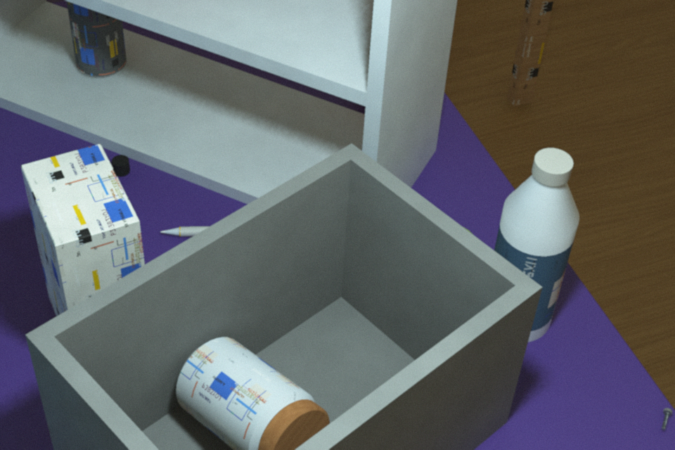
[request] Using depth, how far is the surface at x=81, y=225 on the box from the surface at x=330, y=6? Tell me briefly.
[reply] About 317 mm apart.
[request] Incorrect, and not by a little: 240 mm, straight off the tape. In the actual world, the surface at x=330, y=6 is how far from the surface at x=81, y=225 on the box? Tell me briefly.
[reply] Using the given value, 240 mm.
